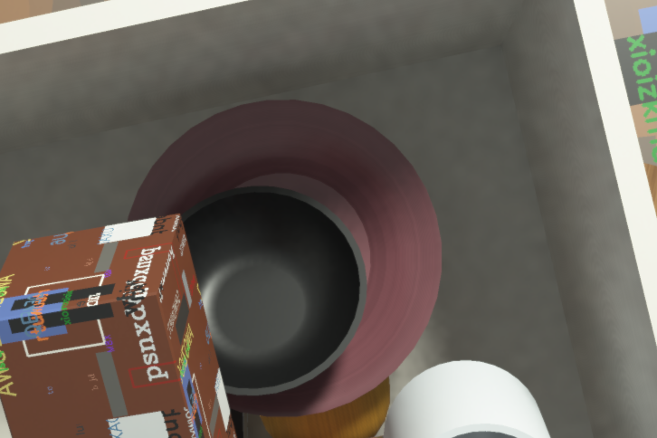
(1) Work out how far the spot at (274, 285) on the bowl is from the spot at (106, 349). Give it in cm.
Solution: 17.8 centimetres
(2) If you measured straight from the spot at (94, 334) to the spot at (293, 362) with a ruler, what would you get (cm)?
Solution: 16.8 centimetres
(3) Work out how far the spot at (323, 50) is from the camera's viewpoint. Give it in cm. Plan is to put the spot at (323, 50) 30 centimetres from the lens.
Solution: 87.7 centimetres
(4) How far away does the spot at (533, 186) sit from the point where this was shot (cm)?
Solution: 95.8 centimetres
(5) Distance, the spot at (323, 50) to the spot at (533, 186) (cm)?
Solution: 14.2 centimetres
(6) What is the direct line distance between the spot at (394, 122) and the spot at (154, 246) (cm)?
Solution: 24.8 centimetres
